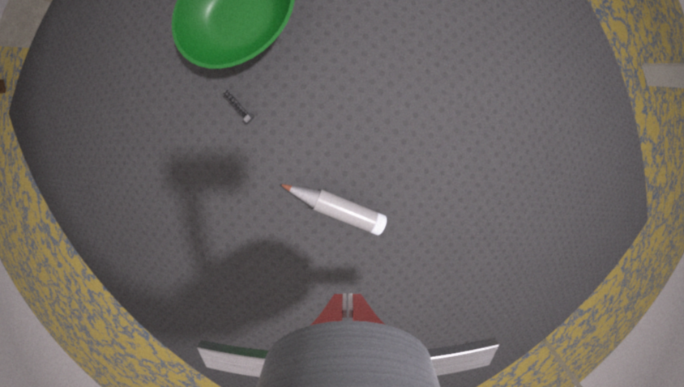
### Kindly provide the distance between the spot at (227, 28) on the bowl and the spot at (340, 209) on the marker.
~7.4 in

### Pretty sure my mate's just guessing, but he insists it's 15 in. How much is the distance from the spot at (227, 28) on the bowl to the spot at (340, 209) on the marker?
~7.4 in

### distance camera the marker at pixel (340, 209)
~8.5 in

